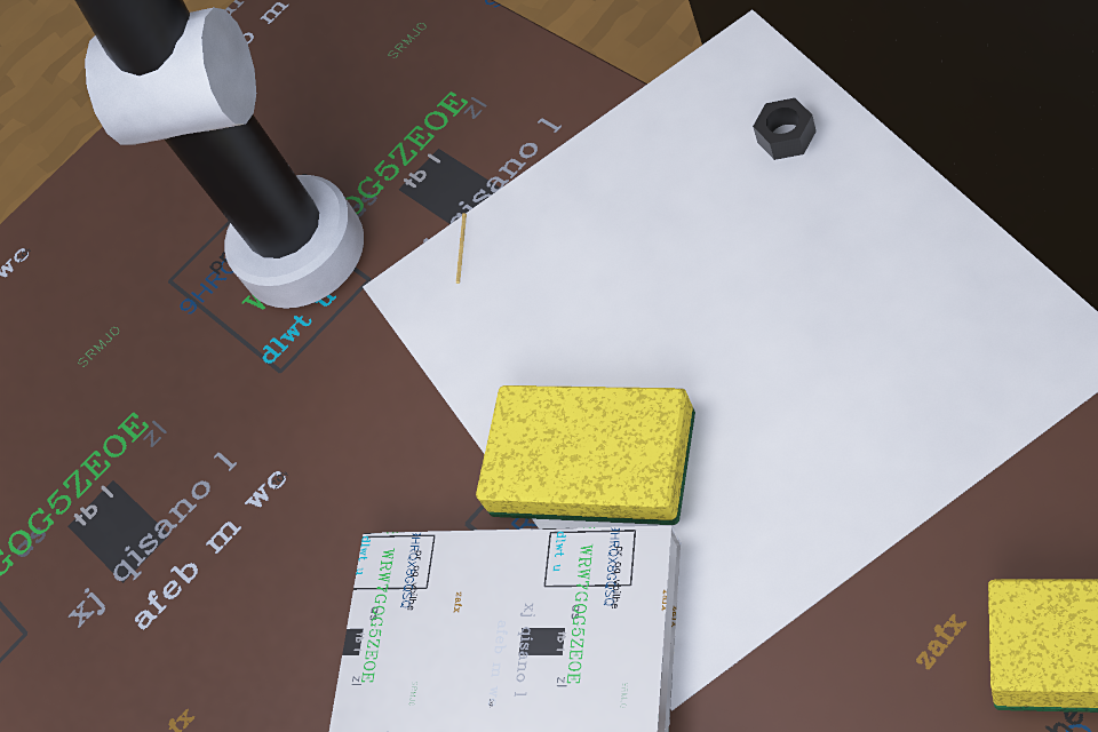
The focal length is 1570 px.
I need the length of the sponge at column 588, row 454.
0.116 m.

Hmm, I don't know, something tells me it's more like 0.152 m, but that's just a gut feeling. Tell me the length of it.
0.116 m.

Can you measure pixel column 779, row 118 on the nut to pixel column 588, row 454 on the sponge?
0.259 m.

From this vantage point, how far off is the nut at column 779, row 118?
0.978 m.

